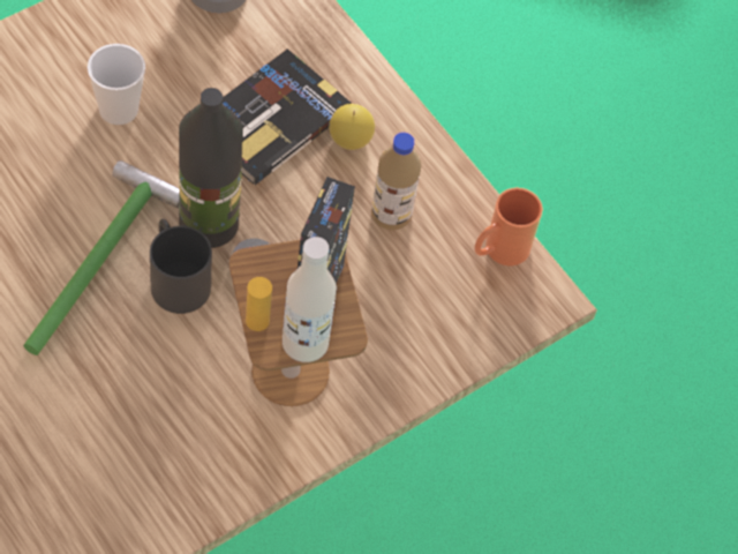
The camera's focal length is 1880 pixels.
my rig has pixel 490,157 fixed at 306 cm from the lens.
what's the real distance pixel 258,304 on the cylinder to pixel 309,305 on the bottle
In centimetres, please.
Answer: 8 cm
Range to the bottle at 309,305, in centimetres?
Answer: 187 cm
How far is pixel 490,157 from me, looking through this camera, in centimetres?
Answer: 306 cm
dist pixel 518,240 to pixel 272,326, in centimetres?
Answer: 36 cm
